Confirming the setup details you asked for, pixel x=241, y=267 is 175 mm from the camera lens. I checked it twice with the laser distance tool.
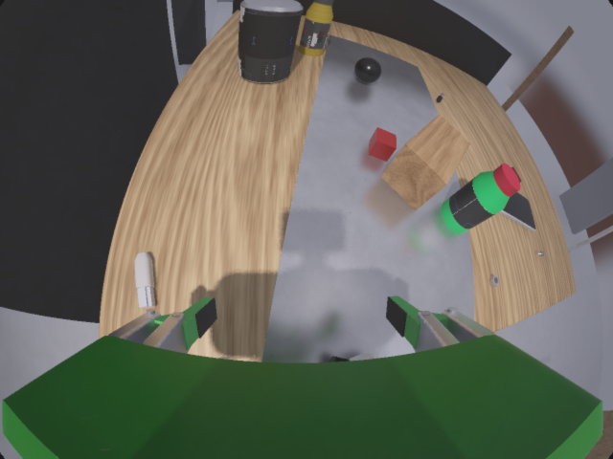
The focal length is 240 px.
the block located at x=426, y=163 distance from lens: 183 mm
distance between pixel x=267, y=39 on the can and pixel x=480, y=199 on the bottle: 280 mm
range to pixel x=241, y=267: 175 mm
